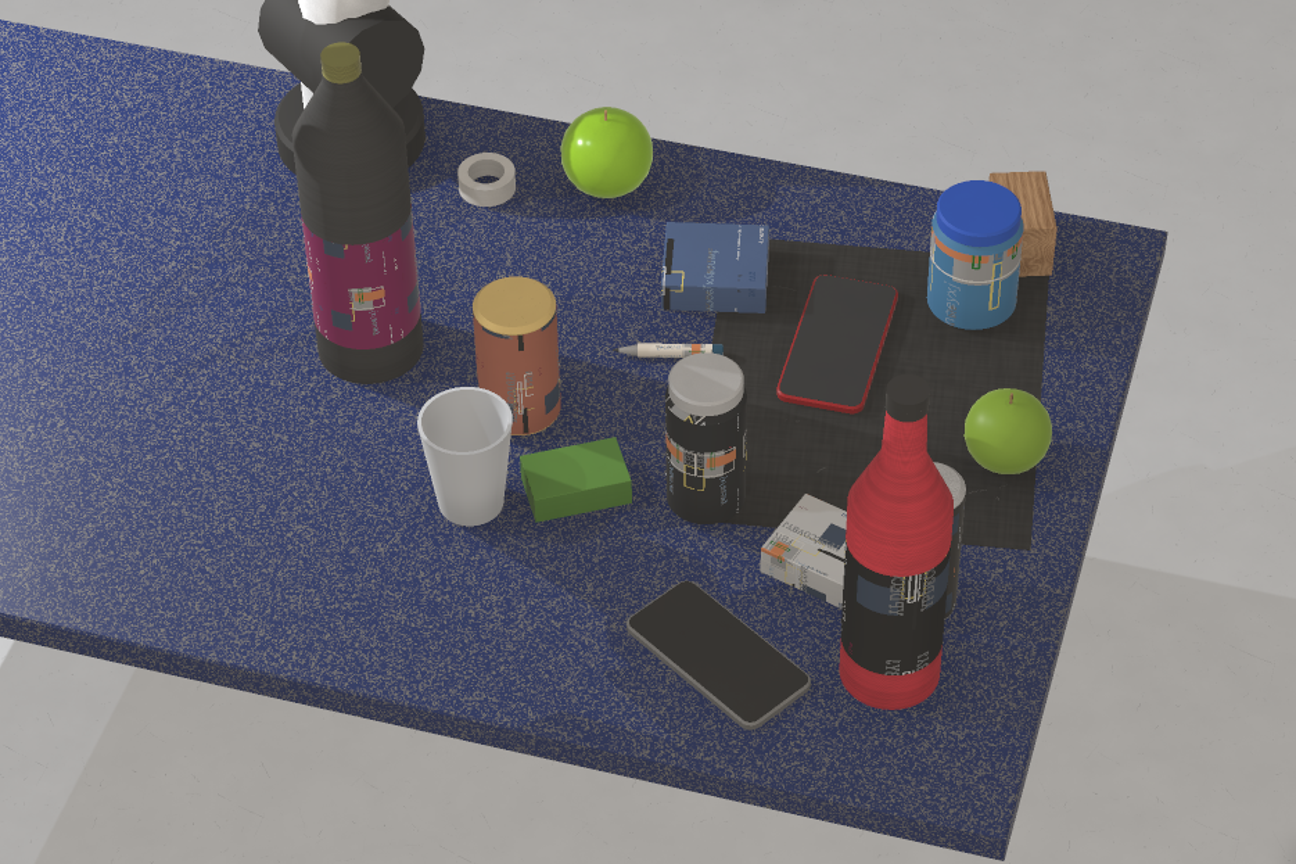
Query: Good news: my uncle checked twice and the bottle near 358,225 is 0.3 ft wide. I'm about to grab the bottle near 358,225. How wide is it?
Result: 0.3 ft wide.
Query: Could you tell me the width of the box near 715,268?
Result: 0.3 ft
